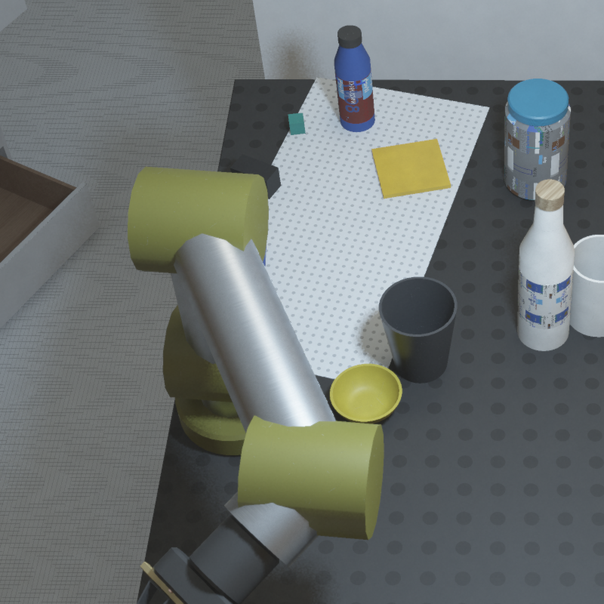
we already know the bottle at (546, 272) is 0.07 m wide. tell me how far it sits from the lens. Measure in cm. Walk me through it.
Real size = 7.0 cm (from the question)
Edges: (518, 263), (573, 266)
Apparent size = sqrt((573 - 518)^2 + (266 - 263)^2) = 55 px
Focal length ≈ 1390 px
Depth = focal length * real size / apparent size = 1390 * 7.0 / 55 = 176.9 cm
